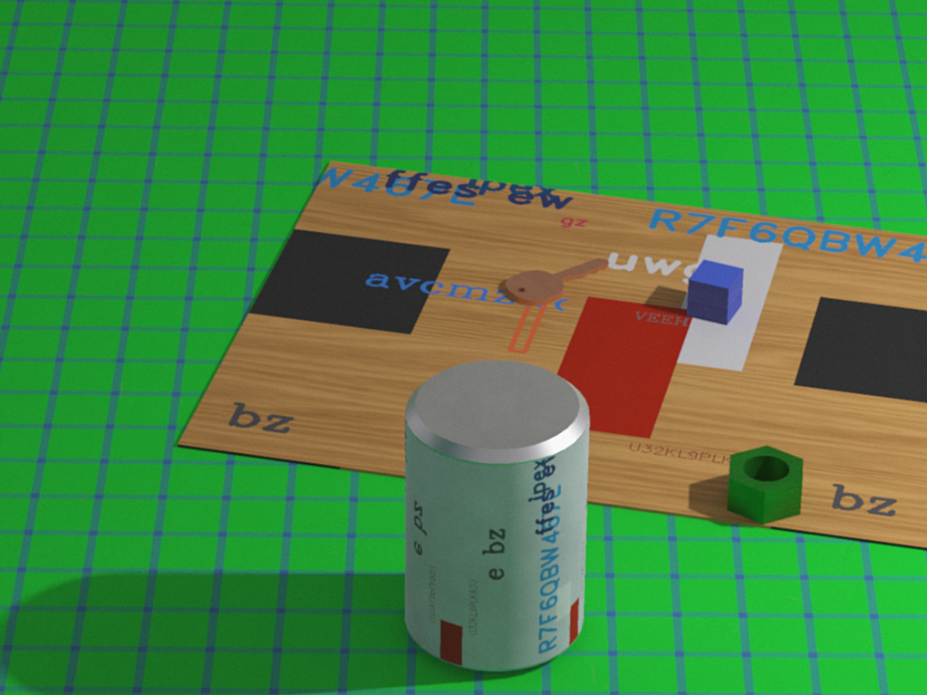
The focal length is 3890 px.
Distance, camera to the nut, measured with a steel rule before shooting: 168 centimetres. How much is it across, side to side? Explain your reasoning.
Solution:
Distance from the camera: about 168.0 cm (given)
Endpoints: (729, 482), (801, 486)
Size in pixels = sqrt((801 - 729)^2 + (486 - 482)^2) = 72 px
Real size = distance from the camera * size in pixels / focal length = 168.0 * 72 / 3890 = 3.1 cm
